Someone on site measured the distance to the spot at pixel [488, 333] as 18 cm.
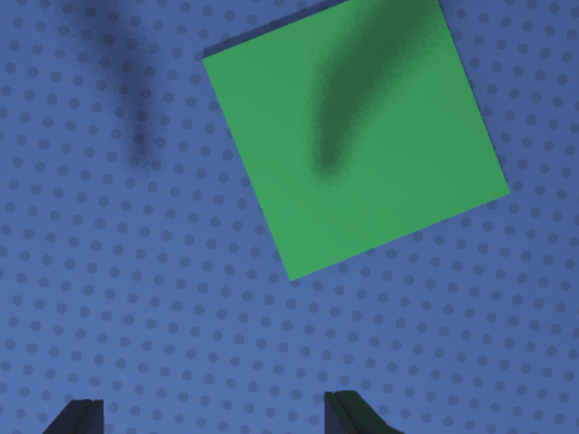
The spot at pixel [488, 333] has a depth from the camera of 18 cm.
